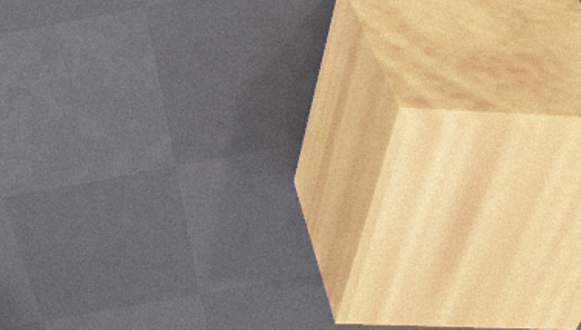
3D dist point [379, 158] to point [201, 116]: 5 centimetres.
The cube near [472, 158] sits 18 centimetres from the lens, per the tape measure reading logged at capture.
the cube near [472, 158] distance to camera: 18 centimetres.
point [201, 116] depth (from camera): 22 centimetres.
